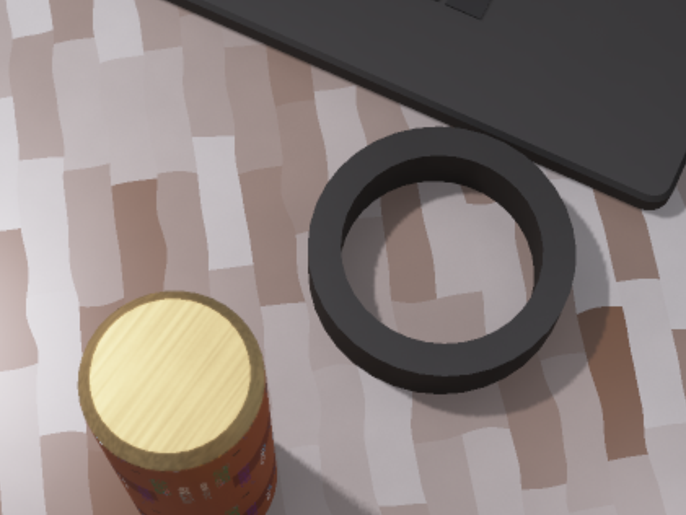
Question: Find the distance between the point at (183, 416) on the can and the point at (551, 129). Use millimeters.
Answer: About 233 millimeters

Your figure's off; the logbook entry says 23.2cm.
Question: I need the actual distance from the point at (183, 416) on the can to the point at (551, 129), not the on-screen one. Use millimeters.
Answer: 232 millimeters

